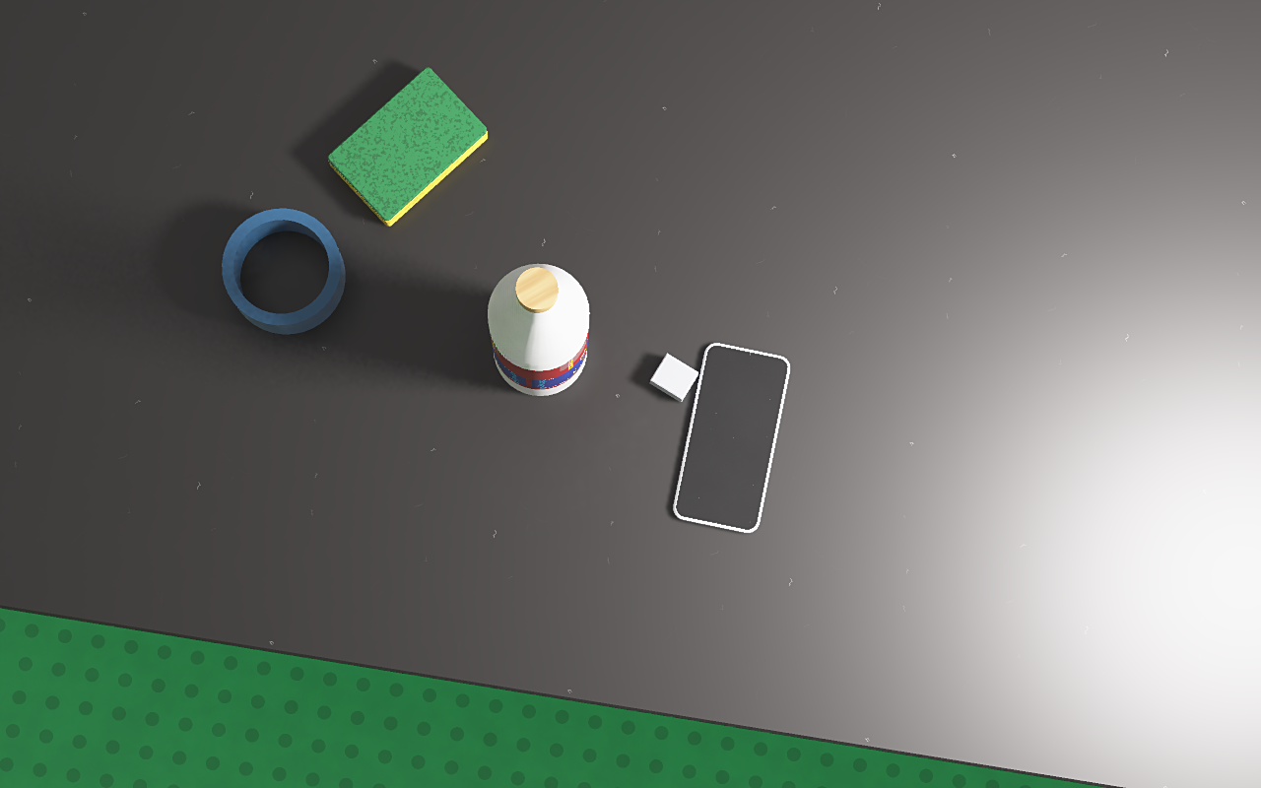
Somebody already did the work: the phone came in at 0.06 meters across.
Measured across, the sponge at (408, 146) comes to 0.07 meters.
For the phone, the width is 0.06 meters.
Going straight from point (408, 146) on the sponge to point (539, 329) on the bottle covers 0.25 meters.
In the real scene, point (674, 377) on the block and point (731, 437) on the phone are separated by 0.06 meters, point to point.
